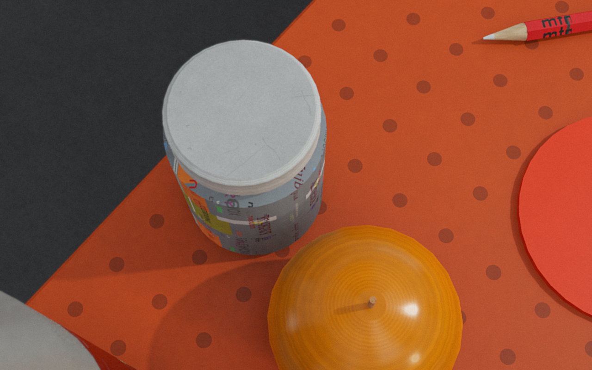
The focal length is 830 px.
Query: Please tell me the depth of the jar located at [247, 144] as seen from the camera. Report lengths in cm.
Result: Roughly 29.9 cm.
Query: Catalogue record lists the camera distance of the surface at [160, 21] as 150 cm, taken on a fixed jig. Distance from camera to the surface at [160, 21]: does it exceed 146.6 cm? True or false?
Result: True.
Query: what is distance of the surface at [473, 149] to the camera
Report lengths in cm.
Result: Roughly 43.5 cm.
